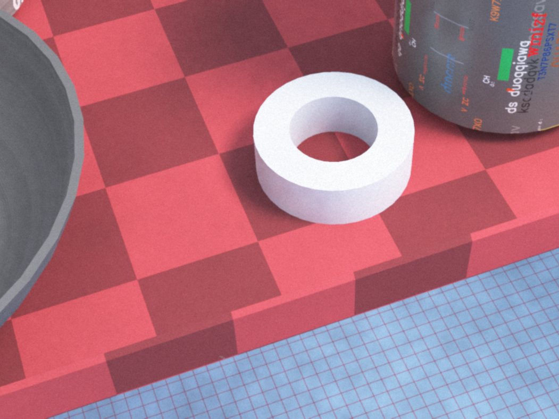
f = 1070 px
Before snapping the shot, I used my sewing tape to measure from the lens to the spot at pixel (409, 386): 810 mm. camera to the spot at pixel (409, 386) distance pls In camera coordinates, the spot at pixel (409, 386) has a depth of 810 mm.
